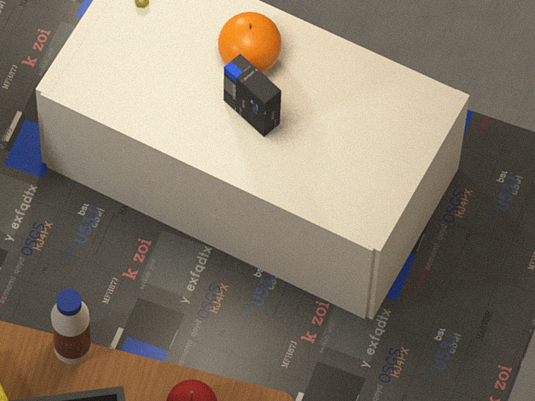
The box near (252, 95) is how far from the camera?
3.61 meters
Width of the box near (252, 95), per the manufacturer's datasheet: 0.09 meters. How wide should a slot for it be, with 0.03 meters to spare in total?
0.12 meters
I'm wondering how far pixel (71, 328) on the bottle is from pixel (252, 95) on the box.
0.34 meters
